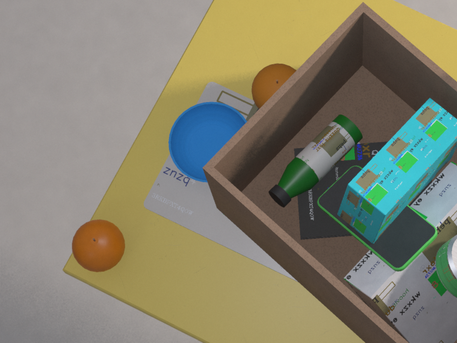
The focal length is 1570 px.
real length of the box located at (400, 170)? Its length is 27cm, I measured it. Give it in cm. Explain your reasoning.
Actual size = 27.0 cm (your figure)
There's nothing to calculate: the length is 27.0 cm.
